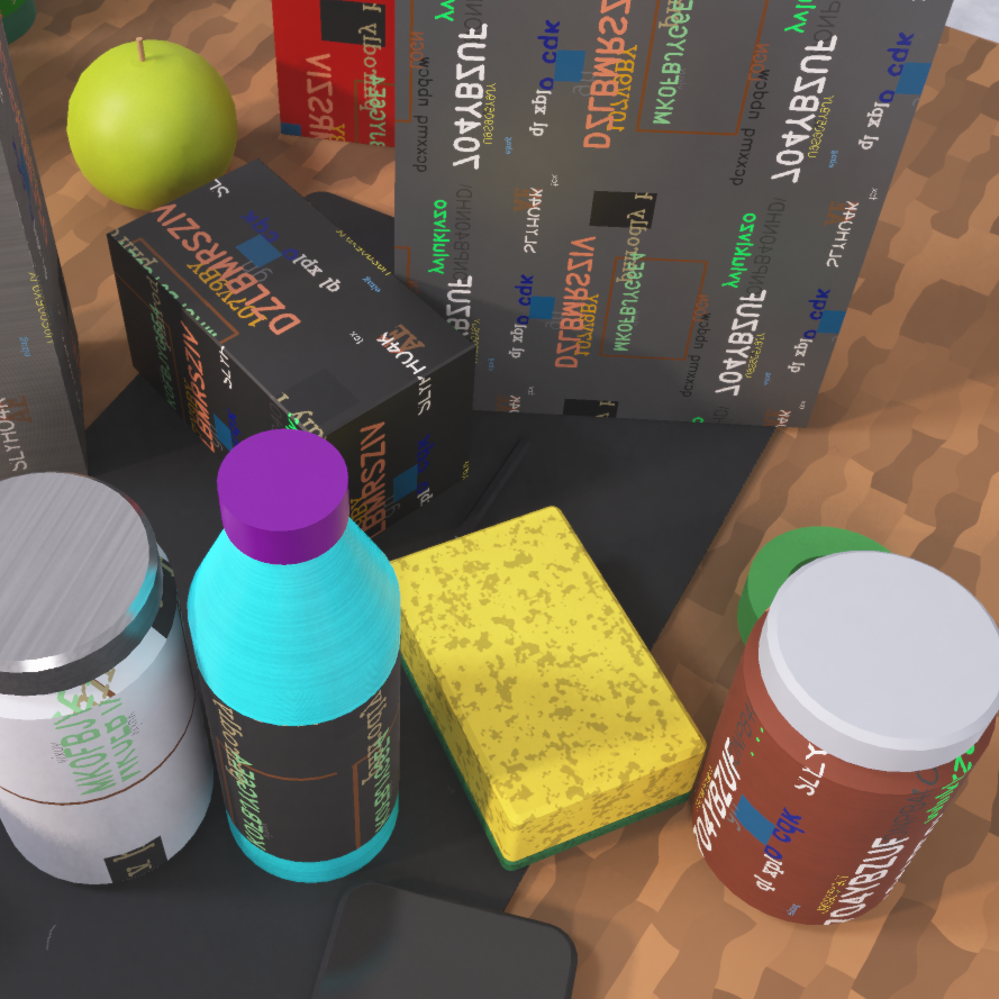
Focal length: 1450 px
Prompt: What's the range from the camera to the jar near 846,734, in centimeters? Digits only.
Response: 35.2

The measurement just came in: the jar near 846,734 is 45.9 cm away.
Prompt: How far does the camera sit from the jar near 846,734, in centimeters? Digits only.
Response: 45.9

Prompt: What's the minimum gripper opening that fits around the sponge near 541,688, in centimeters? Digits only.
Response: 9.2

